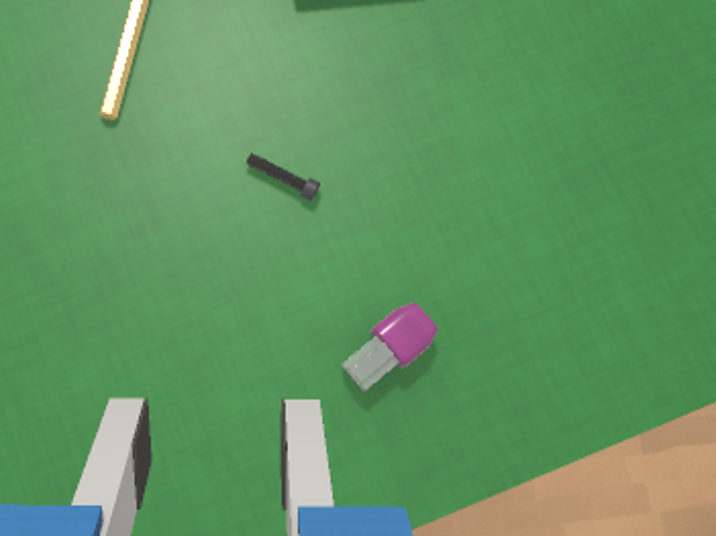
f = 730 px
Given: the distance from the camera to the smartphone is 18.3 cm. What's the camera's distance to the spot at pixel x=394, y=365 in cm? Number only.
25
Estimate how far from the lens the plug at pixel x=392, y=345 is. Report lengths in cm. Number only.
24.7
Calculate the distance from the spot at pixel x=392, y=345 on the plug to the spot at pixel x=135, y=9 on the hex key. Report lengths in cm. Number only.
15.8
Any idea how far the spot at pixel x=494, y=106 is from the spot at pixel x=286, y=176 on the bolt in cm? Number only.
8.4
